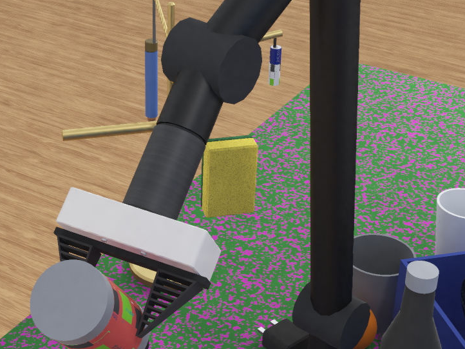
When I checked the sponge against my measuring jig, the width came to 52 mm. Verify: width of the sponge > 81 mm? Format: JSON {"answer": false}
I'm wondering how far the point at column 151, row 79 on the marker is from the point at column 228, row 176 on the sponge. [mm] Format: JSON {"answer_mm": 250}
